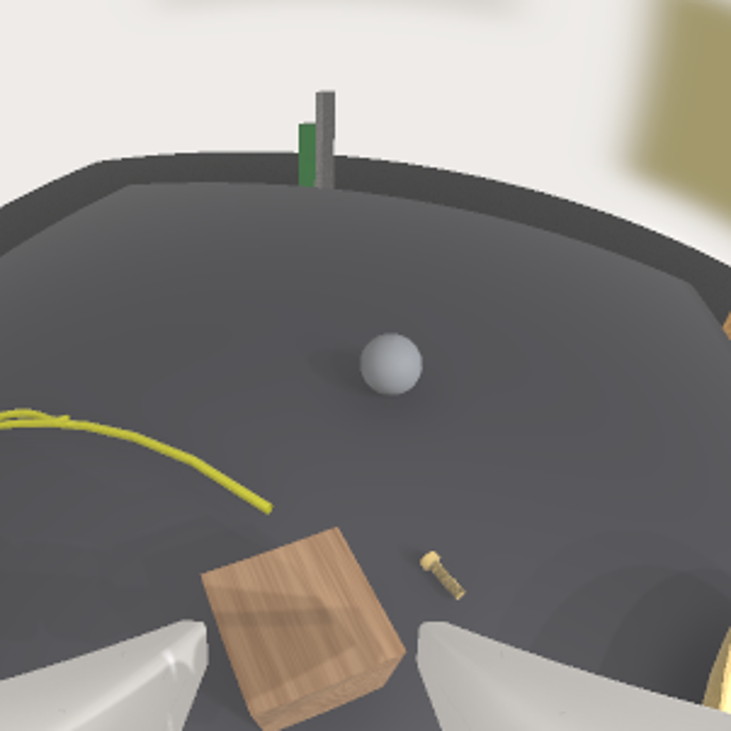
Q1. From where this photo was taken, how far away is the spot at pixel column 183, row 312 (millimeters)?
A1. Close to 371 millimeters.

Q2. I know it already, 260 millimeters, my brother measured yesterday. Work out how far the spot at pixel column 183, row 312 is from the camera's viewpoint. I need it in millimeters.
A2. 260 millimeters, going by the figure you gave.

